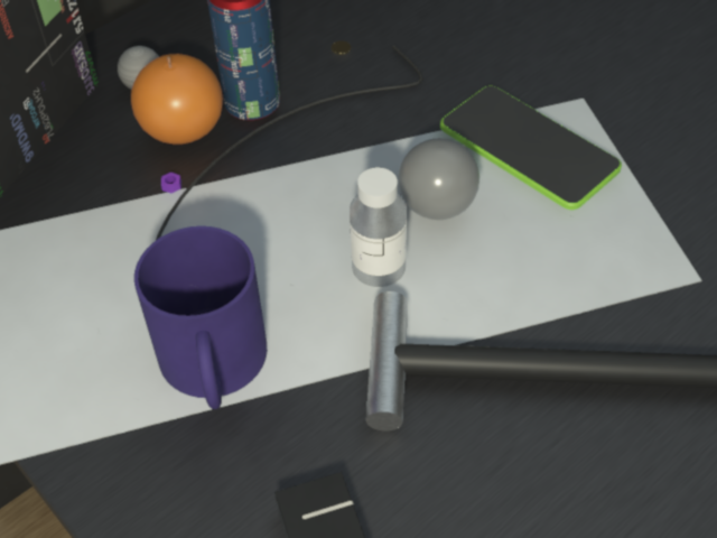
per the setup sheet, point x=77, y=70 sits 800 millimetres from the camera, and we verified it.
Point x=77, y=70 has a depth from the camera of 800 millimetres.
